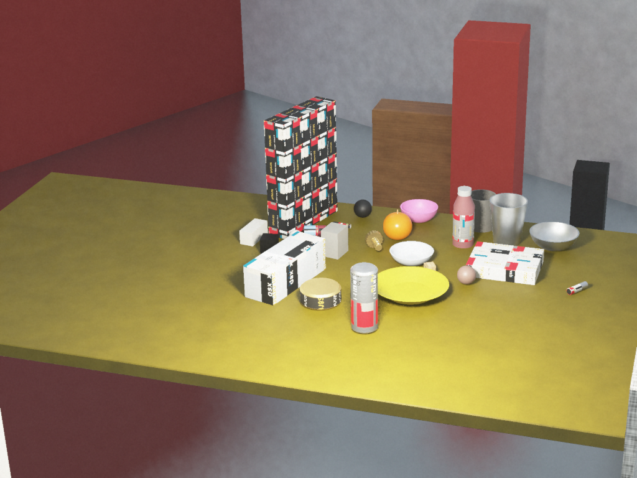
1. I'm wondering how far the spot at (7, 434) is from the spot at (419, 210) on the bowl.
5.3 ft
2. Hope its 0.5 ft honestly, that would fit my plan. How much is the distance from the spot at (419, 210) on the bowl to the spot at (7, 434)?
5.3 ft
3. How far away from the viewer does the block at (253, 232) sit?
9.2 ft
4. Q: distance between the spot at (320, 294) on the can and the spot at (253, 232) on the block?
1.1 ft
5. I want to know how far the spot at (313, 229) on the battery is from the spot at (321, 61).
11.6 ft
